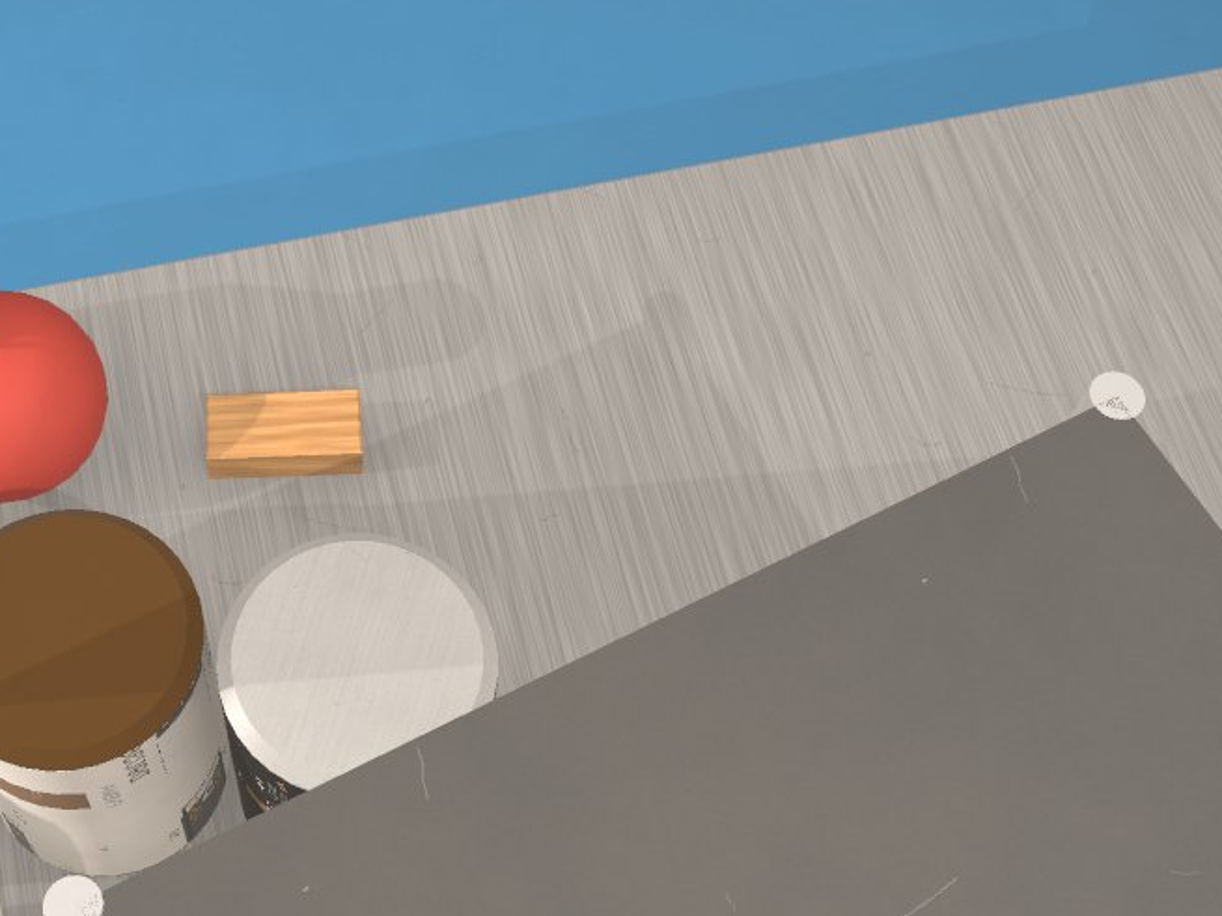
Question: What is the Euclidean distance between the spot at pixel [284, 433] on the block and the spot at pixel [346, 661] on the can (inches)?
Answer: approx 5.9 inches

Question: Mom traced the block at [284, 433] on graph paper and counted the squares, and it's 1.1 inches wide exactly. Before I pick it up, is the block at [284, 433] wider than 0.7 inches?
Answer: yes

